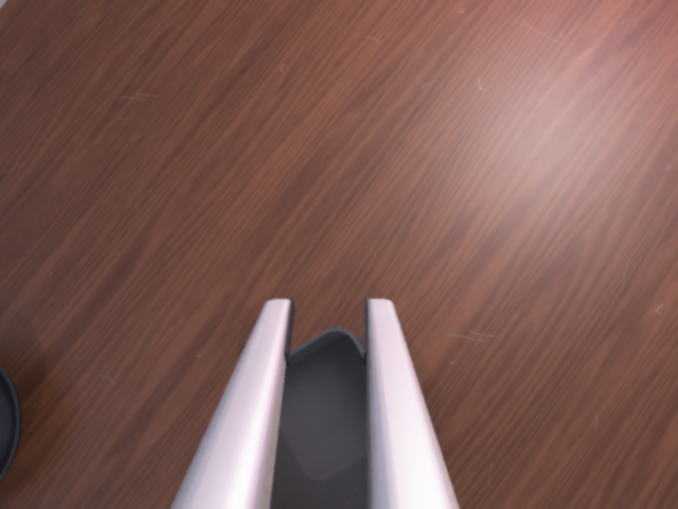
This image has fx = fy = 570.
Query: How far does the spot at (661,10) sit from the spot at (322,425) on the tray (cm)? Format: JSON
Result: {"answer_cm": 44.4}
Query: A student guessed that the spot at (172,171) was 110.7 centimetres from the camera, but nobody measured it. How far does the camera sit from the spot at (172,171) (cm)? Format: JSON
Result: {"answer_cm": 51.8}
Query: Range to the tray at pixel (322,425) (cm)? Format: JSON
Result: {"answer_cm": 44.3}
